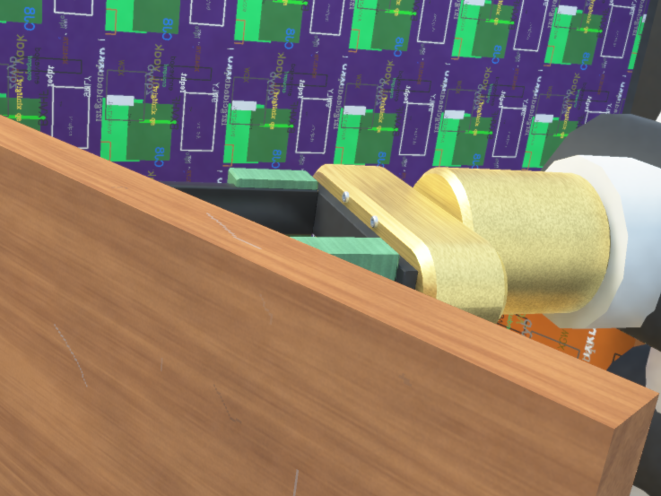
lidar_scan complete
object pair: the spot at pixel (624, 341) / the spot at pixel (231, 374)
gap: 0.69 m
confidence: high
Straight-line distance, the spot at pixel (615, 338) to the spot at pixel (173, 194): 0.68 m.
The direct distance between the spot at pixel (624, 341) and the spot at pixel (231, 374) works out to 0.69 m.
